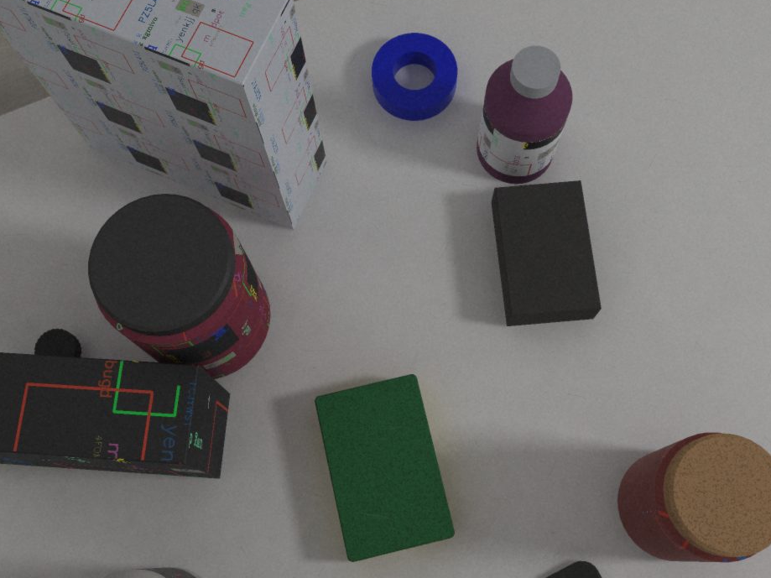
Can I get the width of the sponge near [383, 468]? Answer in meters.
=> 0.068 m
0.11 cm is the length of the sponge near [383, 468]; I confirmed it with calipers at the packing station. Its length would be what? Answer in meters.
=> It looks closer to 0.106 m, so I'd double-check that 0.11 cm.
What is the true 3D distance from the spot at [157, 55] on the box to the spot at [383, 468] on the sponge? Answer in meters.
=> 0.292 m
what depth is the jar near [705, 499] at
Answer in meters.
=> 0.5 m
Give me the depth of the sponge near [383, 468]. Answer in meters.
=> 0.603 m
